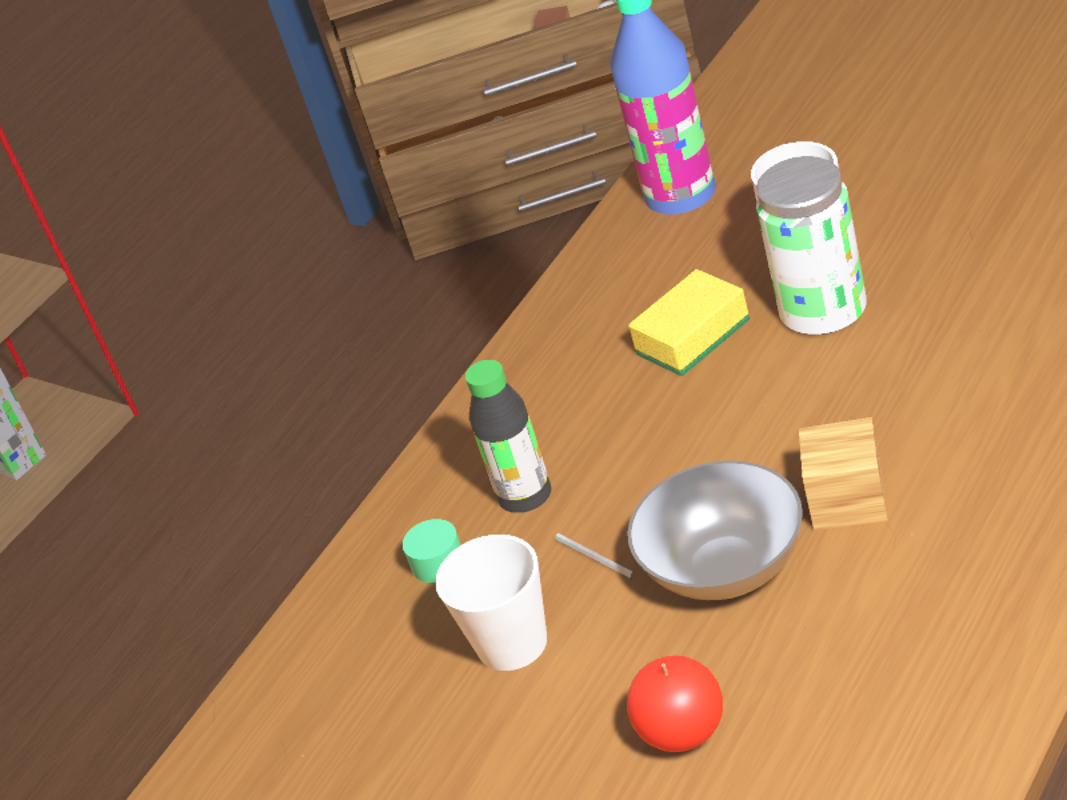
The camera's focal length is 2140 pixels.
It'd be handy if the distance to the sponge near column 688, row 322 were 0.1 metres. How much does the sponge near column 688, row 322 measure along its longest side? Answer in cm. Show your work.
Depth ≈ 183.1 cm
Edge pixels: (645, 358), (734, 285)
Size in pixels = √((734 - 645)² + (358 - 285)²) = 115 px
Physical size = depth · size in pixels / focal length = 183.1 · 115 / 2140 = 9.8 cm
